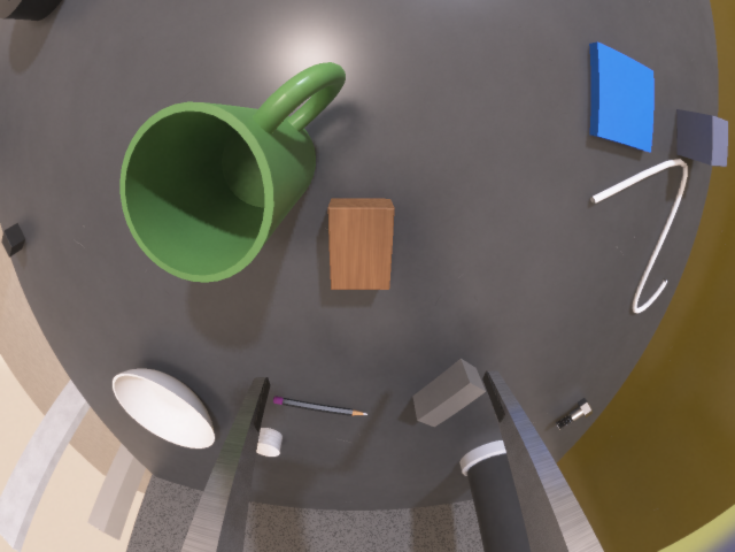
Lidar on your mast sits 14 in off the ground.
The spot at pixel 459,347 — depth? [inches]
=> 9.8
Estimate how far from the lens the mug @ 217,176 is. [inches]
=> 6.3
